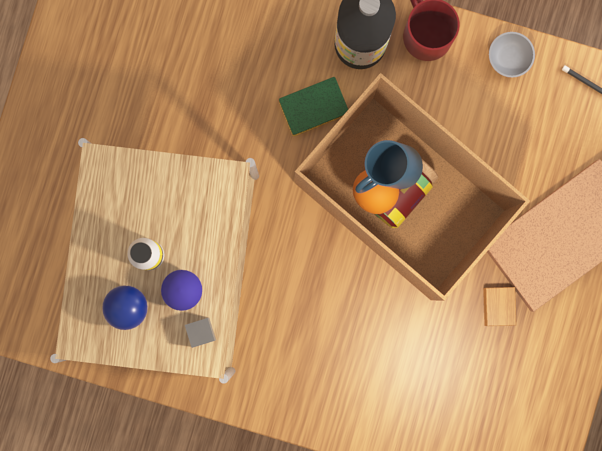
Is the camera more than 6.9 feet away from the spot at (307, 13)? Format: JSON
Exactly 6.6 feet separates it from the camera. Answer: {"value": false}
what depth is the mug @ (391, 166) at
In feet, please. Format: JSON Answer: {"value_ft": 6.1}
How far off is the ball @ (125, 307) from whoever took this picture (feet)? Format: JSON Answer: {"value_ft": 5.7}
